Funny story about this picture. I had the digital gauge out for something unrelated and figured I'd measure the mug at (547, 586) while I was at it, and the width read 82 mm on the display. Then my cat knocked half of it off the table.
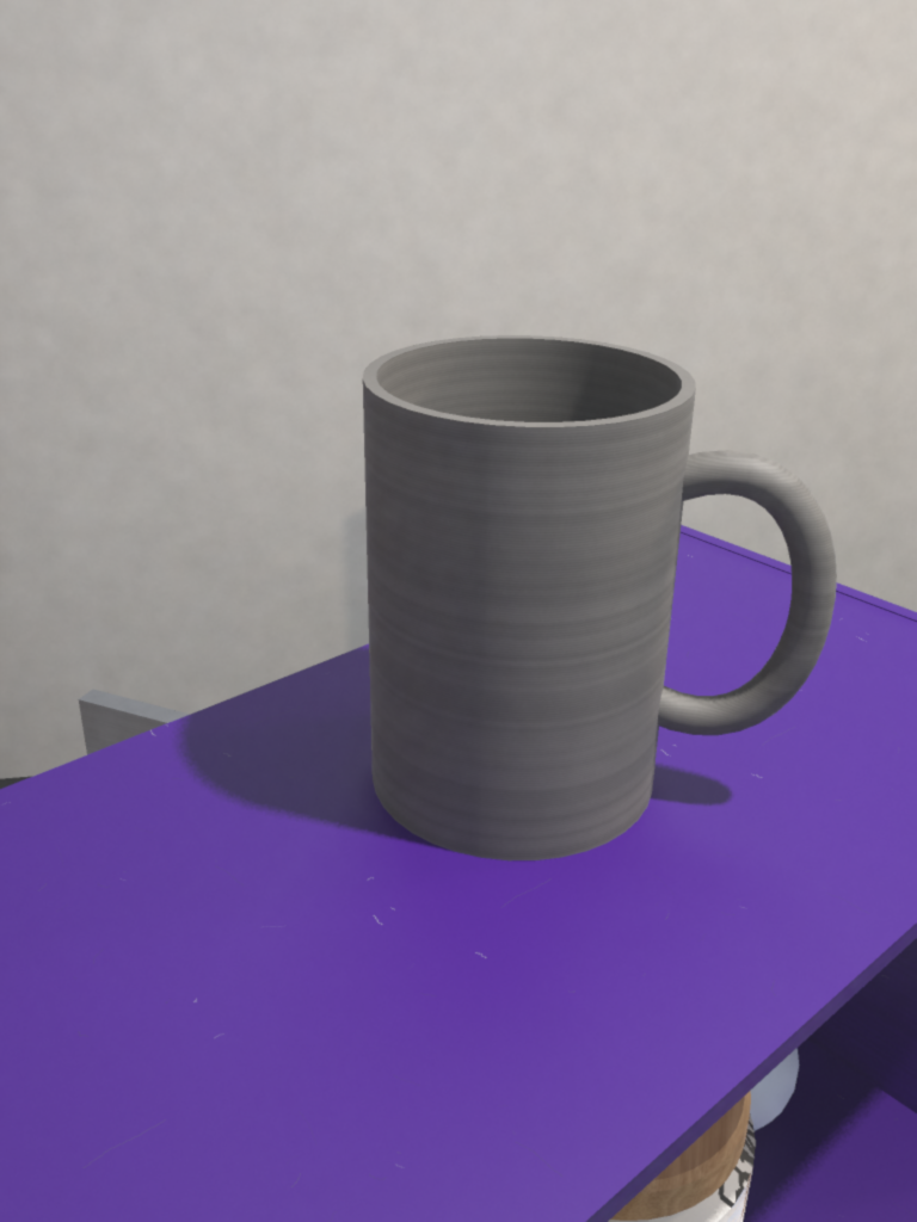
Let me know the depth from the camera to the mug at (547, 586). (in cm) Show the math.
Real span = 8.2 cm (your figure)
Edges: (368, 601), (834, 590)
Span in the image = √((834 - 368)² + (601 - 590)²) = 466 px
Focal length ≈ 1160 px
Depth = focal length × real span / span in the image = 1160 × 8.2 / 466 = 20.4 cm
